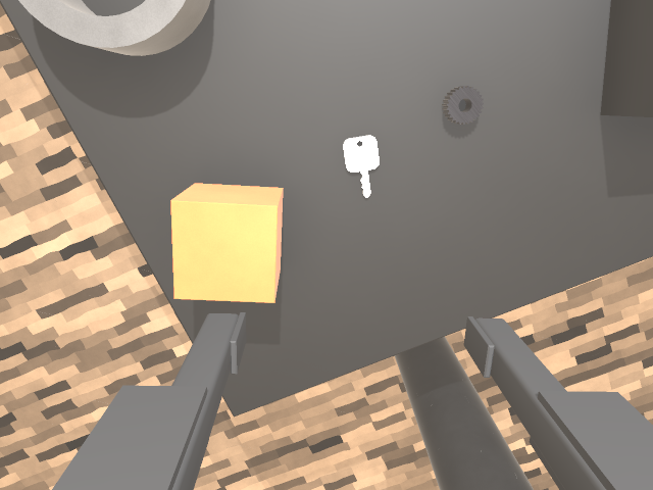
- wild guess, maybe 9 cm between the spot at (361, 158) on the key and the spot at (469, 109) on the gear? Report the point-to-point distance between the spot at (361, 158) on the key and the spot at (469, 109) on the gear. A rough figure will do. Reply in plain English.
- The straight-line distance between the spot at (361, 158) on the key and the spot at (469, 109) on the gear is 8 cm.
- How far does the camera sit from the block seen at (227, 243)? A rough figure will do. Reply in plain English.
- Relative to the camera, the block seen at (227, 243) sits at a depth of 28 cm.
